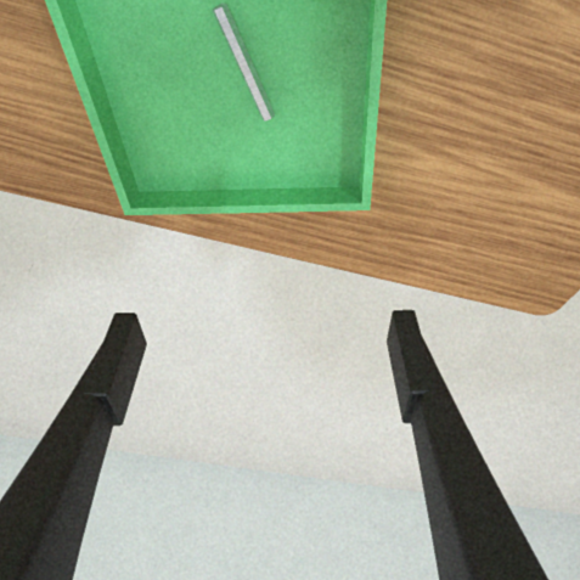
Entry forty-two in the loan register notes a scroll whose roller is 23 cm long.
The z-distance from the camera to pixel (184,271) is 38 cm.
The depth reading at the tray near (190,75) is 26 cm.
